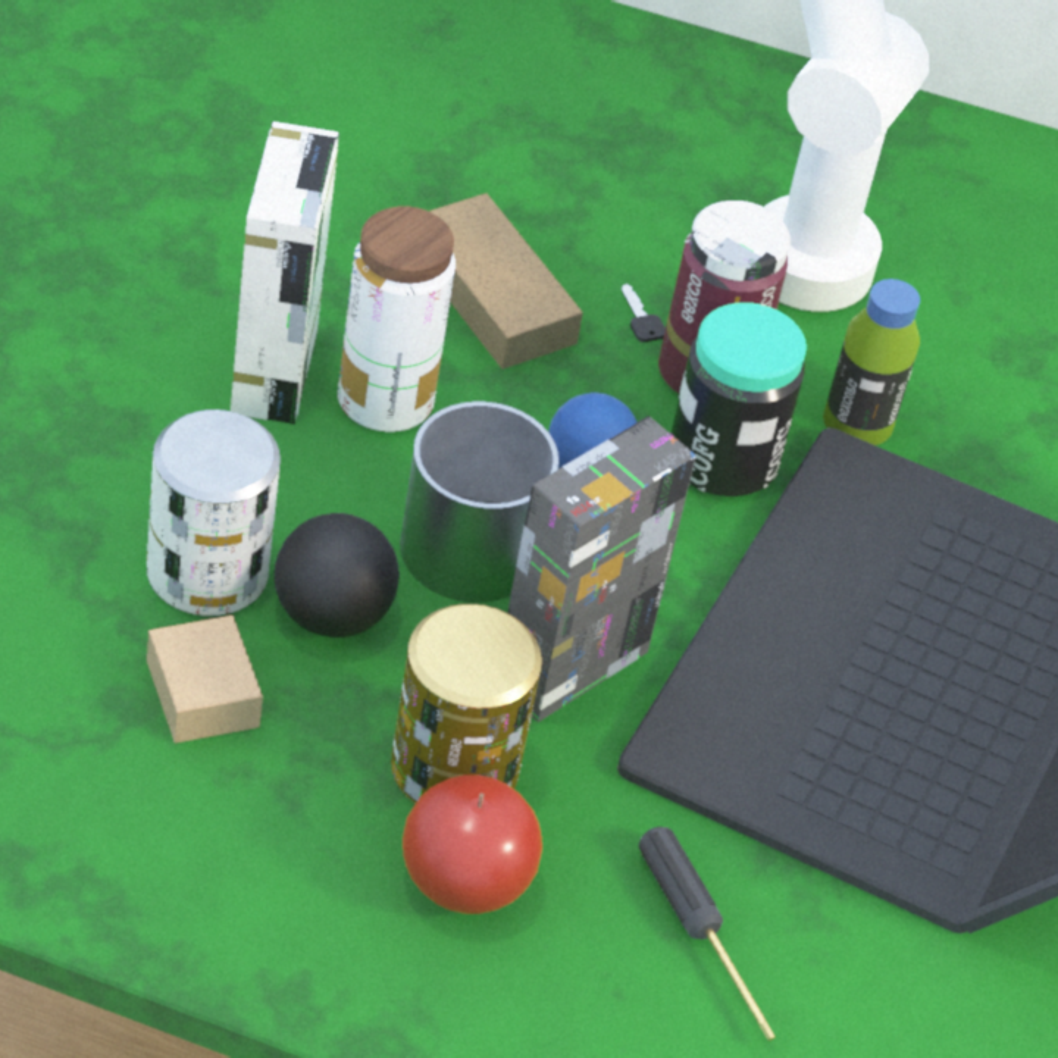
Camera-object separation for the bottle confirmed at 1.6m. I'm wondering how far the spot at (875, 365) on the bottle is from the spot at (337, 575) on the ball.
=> I get 0.3m.
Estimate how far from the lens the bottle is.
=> It's 1.6m away.
